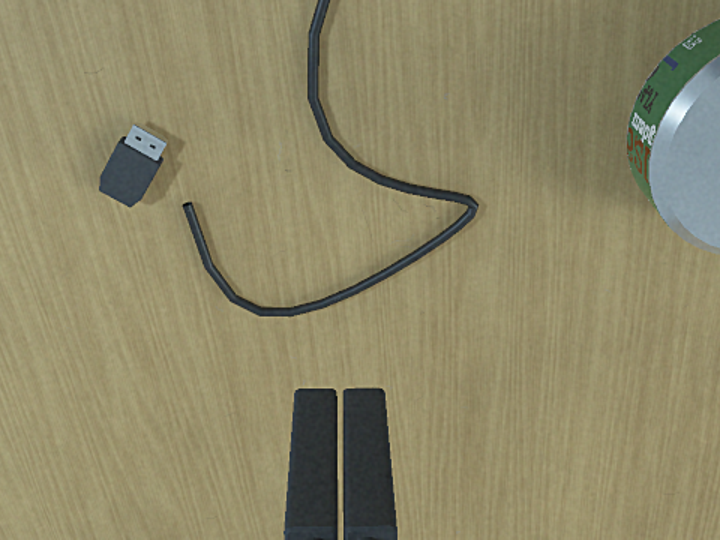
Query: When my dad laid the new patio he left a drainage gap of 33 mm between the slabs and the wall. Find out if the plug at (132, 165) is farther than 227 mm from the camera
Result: yes
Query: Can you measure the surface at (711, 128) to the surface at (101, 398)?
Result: 286 mm
